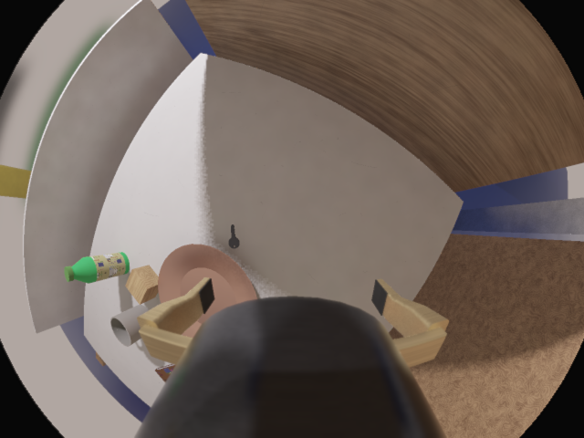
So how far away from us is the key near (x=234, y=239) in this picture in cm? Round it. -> ~34 centimetres
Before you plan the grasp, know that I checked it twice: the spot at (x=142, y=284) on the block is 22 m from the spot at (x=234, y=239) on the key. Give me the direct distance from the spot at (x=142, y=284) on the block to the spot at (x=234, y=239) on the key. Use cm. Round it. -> Roughly 22 centimetres. The 22 m figure must have the wrong number or unit.
